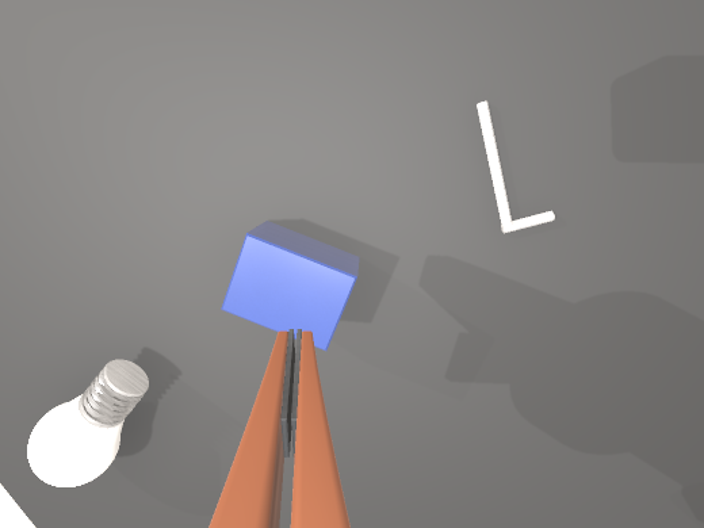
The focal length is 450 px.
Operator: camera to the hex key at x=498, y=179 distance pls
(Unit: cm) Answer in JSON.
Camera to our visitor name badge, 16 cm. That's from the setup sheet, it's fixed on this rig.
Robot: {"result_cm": 21.8}
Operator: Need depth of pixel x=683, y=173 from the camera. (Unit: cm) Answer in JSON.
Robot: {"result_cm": 21.9}
